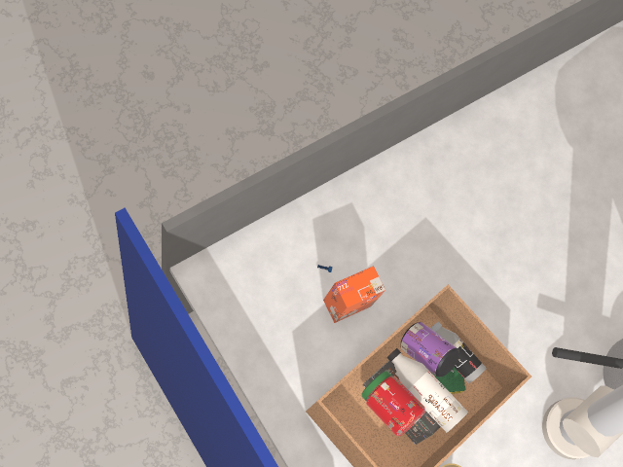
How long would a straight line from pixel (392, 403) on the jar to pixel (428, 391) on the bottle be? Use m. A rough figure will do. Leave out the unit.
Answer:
0.1
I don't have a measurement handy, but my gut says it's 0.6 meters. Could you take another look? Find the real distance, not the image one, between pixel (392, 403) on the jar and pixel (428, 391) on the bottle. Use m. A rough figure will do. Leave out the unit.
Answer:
0.1
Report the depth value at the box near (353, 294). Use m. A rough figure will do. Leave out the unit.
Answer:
2.1
